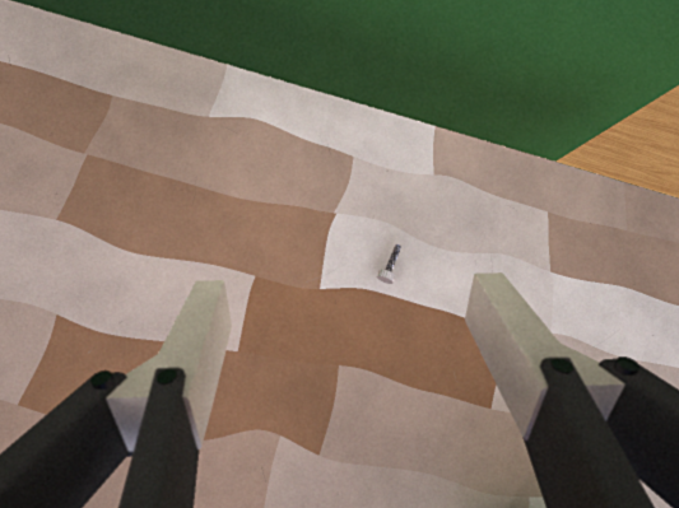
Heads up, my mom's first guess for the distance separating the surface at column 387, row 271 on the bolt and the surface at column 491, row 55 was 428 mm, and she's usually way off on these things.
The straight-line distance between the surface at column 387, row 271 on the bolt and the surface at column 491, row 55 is 462 mm.
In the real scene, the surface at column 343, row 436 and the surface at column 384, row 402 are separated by 27 mm, point to point.
